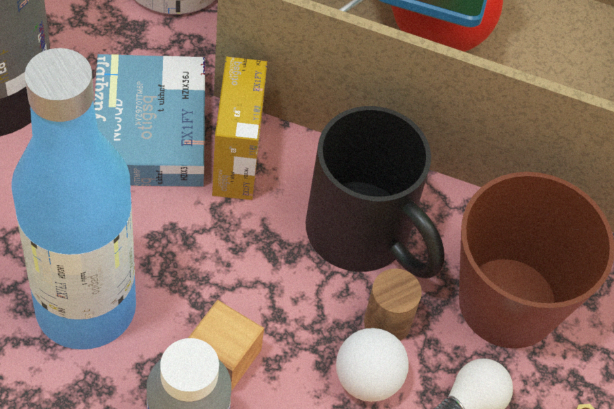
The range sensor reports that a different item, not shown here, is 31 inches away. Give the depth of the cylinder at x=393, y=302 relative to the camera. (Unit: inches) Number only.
30.5

